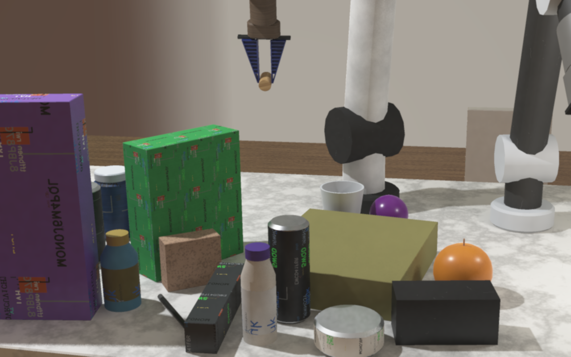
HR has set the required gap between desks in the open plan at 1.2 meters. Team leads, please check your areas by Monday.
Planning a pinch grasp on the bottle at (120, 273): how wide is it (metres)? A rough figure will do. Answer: 0.05 meters
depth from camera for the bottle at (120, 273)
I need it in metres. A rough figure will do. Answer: 1.05 meters
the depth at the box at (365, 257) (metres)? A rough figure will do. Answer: 1.09 meters
